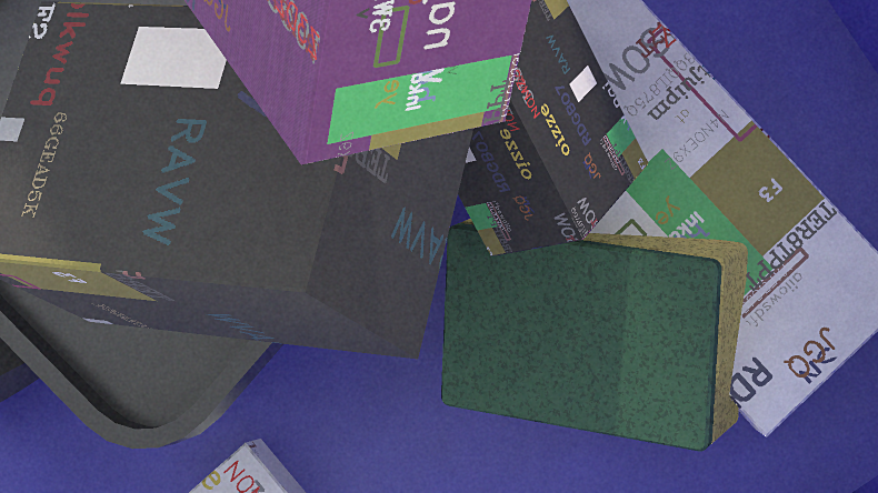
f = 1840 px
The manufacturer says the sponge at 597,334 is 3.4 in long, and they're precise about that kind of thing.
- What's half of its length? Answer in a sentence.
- It works out to 1.7 in.
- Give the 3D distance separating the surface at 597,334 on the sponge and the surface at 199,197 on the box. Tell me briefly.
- 5.4 in
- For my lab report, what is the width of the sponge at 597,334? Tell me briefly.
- 2.2 in wide.
